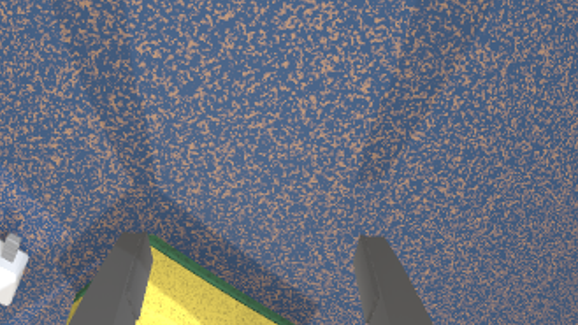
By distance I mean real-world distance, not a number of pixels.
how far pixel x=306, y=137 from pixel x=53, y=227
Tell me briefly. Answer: roughly 114mm
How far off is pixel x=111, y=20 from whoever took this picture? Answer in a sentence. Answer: The depth is 112mm.
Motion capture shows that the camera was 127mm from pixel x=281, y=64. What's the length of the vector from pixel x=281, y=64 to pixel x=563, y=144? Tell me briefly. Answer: 131mm
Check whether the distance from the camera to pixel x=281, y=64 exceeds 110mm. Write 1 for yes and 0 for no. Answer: 1
